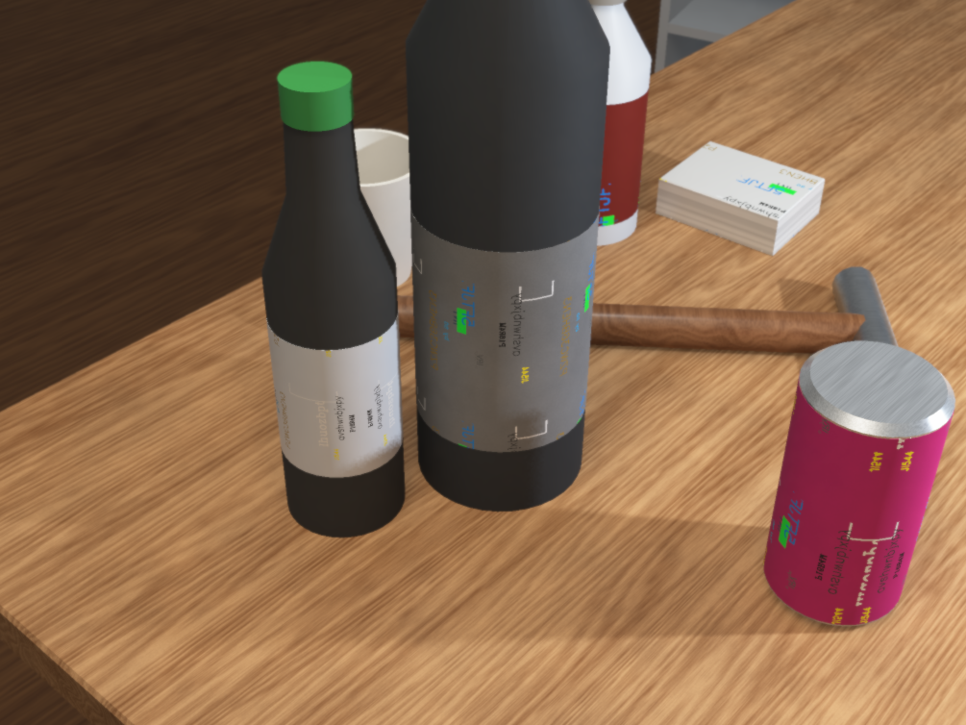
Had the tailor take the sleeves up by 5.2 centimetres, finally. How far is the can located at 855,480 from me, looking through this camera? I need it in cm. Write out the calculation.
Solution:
True size ≈ 13.2 cm
Opposite edges: (812, 619), (890, 344)
Size in pixels = √((890 − 812)² + (619 − 344)²) = 286 px
Focal length ≈ 1280 px
Distance from the camera = focal length × true size ÷ size in pixels = 1280 × 13.2 ÷ 286 = 59.1 cm
